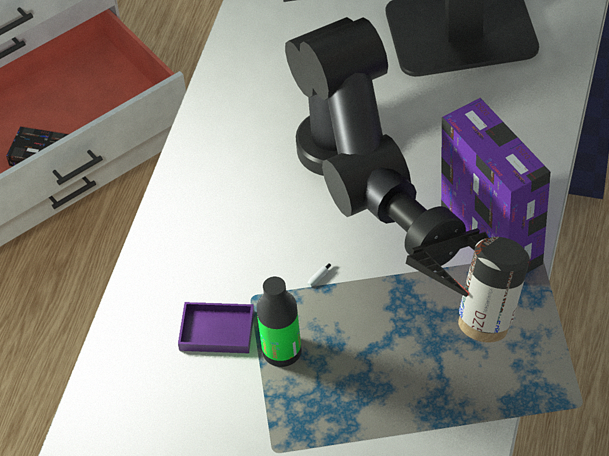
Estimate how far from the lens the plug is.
about 242 cm
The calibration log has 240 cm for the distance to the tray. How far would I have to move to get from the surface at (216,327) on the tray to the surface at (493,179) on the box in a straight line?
about 44 cm
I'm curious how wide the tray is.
about 10 cm
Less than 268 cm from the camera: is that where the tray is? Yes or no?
yes
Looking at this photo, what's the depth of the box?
about 230 cm
